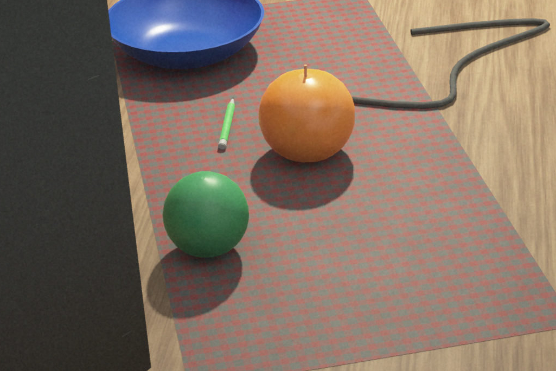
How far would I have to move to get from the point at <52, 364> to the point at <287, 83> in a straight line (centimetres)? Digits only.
46
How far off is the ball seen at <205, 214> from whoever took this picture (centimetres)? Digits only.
96
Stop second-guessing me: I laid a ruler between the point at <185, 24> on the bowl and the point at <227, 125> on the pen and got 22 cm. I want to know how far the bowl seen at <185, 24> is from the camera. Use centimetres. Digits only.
135
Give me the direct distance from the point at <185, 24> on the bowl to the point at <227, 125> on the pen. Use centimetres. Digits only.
22
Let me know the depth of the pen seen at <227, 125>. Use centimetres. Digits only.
117
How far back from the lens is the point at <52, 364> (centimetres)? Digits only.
68
